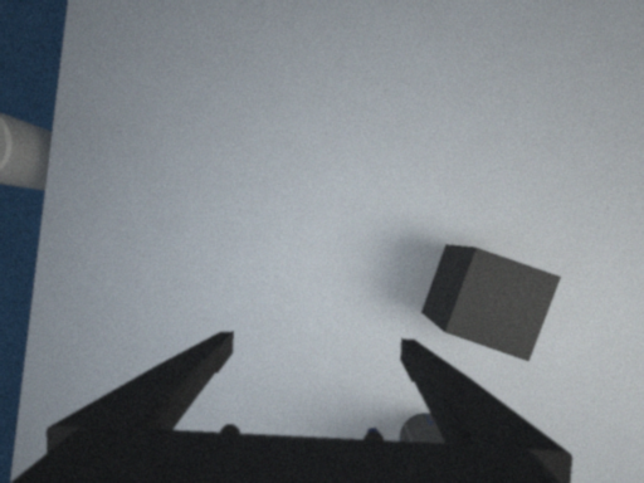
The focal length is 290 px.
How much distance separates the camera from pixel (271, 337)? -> Roughly 37.7 centimetres
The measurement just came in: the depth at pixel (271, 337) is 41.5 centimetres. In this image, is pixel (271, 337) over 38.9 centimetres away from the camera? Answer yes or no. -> Yes
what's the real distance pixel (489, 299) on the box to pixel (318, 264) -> Roughly 21.1 centimetres
